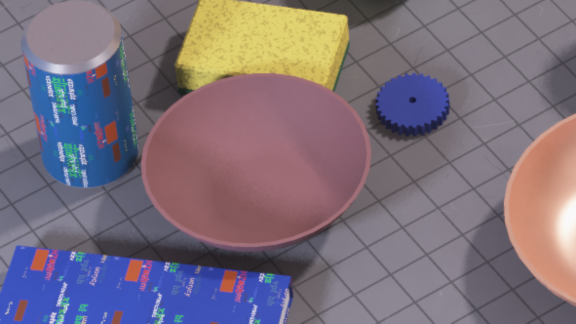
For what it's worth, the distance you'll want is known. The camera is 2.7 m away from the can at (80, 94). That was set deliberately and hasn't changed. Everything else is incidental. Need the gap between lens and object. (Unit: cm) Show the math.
Depth ~ 270.0 cm (from the question)
No estimate is needed, so the answer is 270.0 cm.
